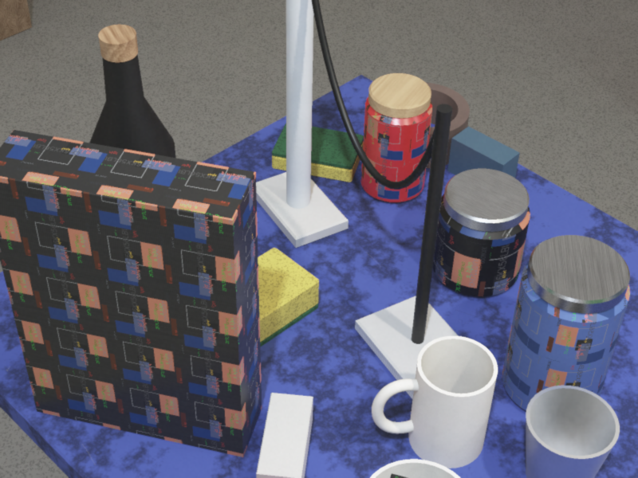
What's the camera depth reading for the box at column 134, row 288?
829 mm

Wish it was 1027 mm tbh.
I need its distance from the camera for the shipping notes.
829 mm

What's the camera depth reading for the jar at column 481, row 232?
1031 mm

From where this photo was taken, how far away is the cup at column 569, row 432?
929 mm

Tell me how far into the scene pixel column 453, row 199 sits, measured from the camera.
1042 mm

